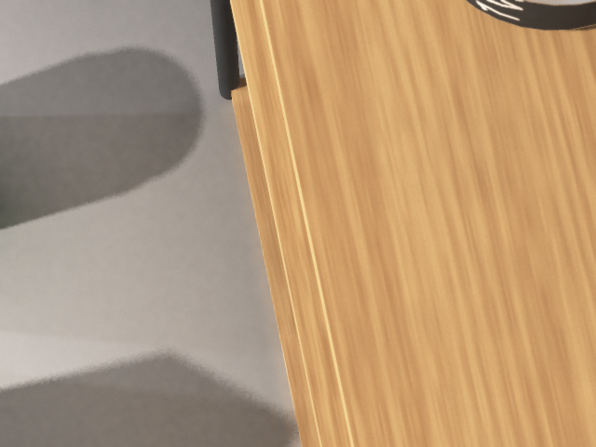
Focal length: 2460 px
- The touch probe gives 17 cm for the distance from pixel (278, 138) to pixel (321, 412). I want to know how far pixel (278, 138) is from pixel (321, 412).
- 17 cm
